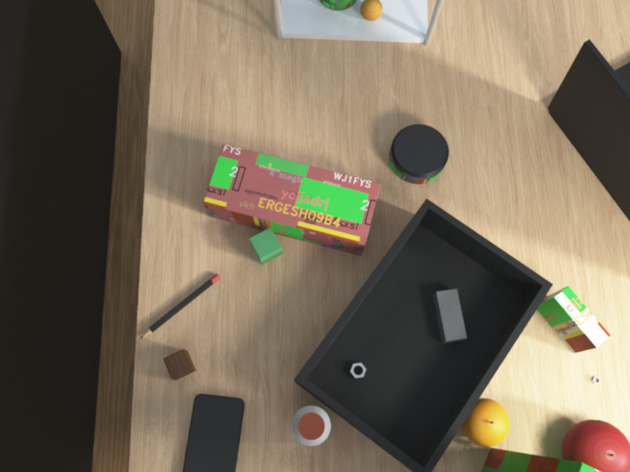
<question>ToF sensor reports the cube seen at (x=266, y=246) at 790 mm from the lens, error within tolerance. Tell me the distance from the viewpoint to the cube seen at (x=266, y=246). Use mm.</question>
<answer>790 mm</answer>
